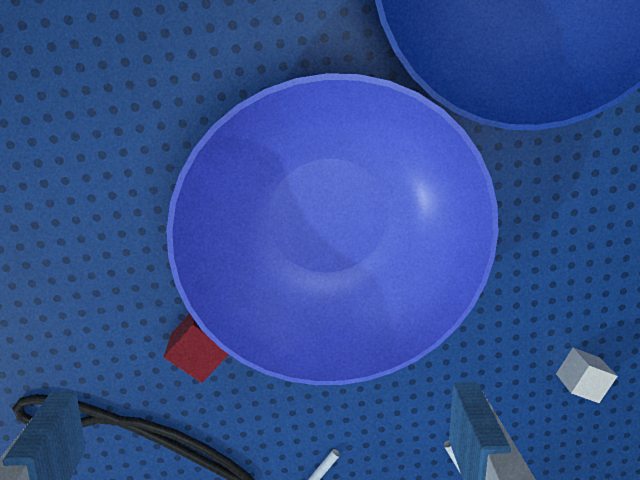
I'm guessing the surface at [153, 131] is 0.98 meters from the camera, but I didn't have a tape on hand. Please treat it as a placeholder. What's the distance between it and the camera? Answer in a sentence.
That's 0.343 meters.
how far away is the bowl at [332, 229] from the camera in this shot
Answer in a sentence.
The bowl at [332, 229] sits about 0.369 meters away.
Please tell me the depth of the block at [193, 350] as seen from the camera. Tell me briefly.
Around 0.363 meters.
